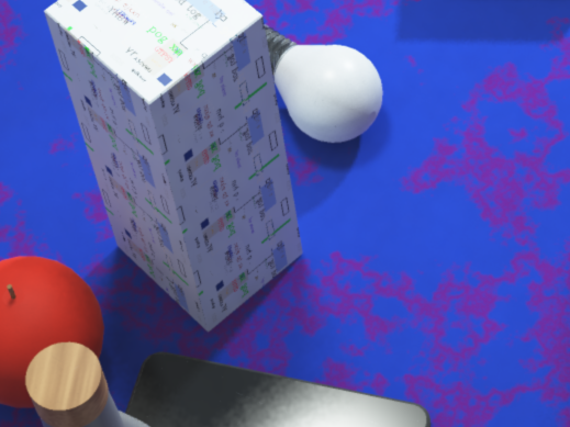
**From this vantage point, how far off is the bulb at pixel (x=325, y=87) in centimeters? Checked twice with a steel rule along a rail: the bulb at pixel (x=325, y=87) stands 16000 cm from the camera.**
It looks closer to 108.4 cm, so I'd double-check that 16000 cm.

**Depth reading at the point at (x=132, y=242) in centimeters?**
107.1 cm

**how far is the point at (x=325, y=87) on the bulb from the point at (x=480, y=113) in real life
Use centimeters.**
9.7 cm

